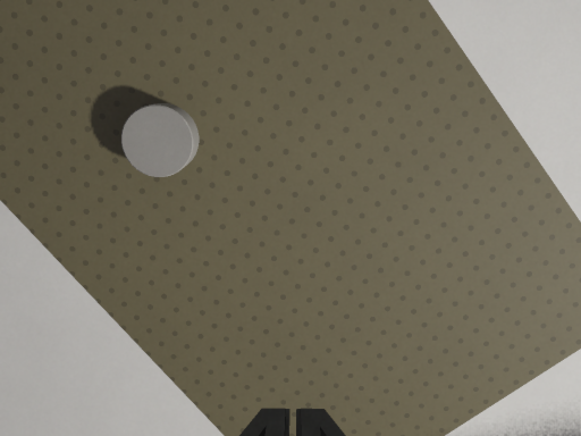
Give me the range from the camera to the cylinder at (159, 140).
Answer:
0.35 m.
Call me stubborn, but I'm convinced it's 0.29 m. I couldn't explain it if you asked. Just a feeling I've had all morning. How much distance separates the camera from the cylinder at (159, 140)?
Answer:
0.35 m.
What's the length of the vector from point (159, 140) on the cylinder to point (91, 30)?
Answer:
0.09 m.
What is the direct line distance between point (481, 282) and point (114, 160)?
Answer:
0.28 m.
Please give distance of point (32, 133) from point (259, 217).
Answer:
0.17 m.
